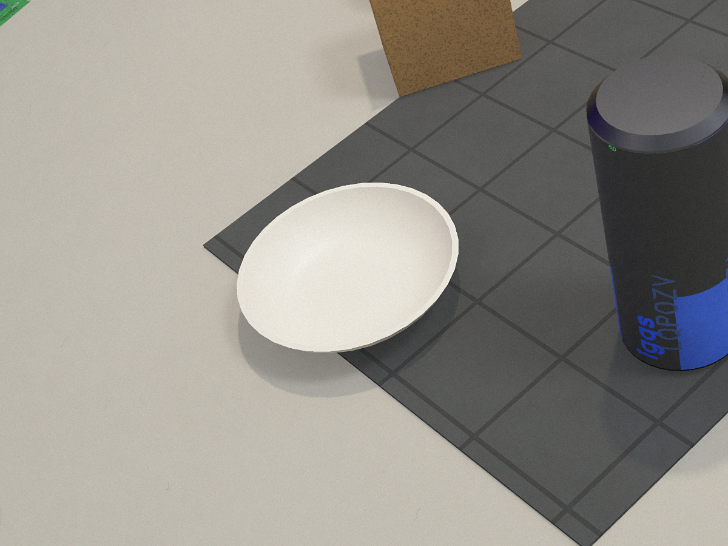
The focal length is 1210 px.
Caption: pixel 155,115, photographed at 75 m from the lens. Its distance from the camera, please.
I think there's been a mix-up: it looks like 74.7 centimetres, not 75 m.
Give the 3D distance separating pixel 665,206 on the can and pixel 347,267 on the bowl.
Approx. 20.2 centimetres.
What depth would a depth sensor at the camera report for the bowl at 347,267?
Approx. 60.5 centimetres.
